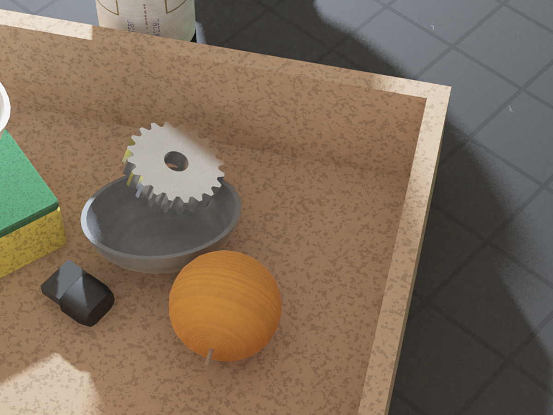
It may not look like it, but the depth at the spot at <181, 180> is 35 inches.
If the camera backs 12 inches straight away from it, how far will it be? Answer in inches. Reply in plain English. That would be 47 inches.
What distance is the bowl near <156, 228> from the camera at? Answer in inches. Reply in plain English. The depth is 36.2 inches.
